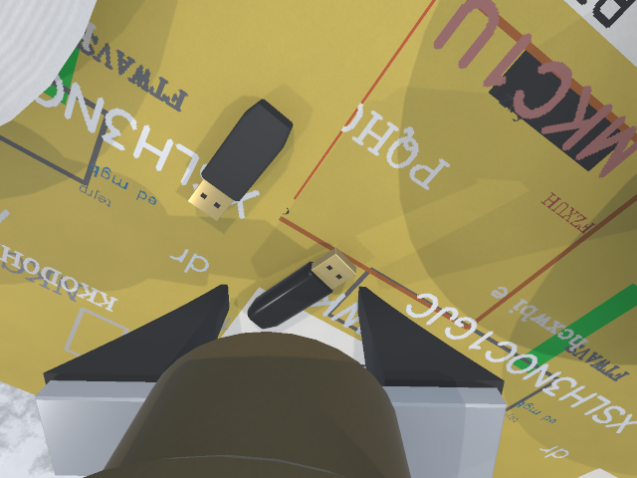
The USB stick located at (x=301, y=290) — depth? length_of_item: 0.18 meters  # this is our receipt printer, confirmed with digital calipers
0.15 meters
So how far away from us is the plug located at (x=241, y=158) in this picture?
0.12 meters
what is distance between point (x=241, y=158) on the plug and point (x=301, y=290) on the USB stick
0.05 meters
